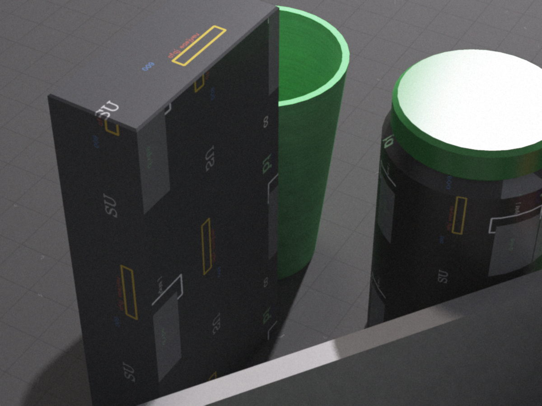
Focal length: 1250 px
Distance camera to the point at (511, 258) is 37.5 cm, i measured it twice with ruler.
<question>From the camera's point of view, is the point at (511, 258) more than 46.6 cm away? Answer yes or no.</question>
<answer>no</answer>
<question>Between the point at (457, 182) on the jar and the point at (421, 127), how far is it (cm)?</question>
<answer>1.9 cm</answer>
